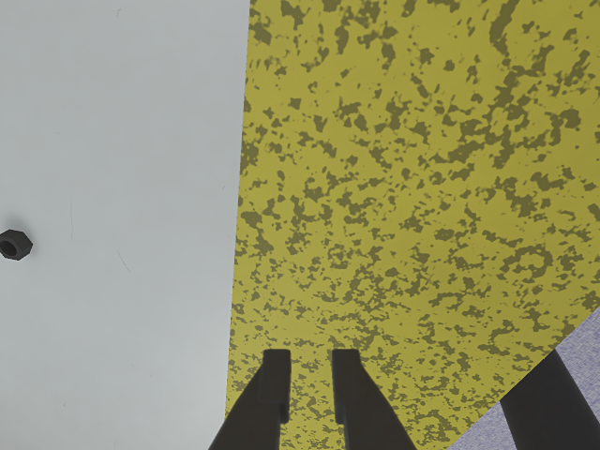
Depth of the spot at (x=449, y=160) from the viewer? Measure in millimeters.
161
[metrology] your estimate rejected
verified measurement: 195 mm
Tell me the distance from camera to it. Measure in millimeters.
195
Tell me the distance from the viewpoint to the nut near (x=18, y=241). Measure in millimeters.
263
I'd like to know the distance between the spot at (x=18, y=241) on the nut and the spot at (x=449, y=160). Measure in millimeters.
296
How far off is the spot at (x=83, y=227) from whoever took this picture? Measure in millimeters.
257
